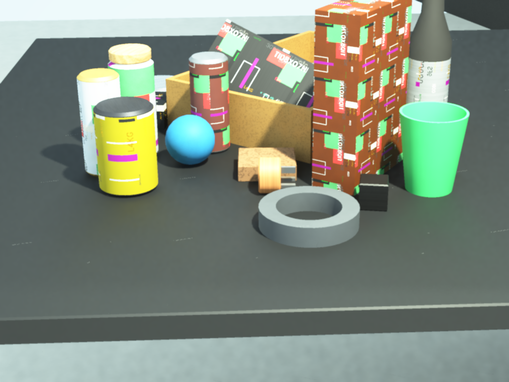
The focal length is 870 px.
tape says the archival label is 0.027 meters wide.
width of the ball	0.065 meters
